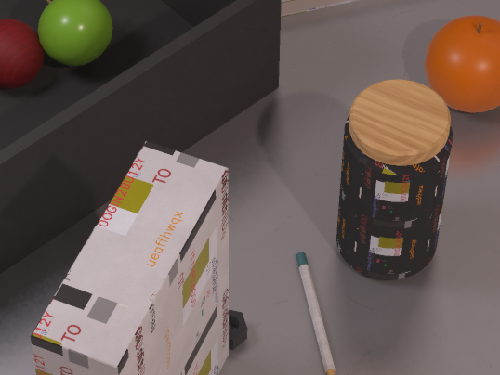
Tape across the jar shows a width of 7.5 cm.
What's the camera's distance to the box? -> 113 cm
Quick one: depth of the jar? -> 131.6 cm
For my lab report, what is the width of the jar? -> 7.5 cm
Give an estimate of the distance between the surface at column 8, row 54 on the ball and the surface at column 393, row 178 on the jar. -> 35.7 cm
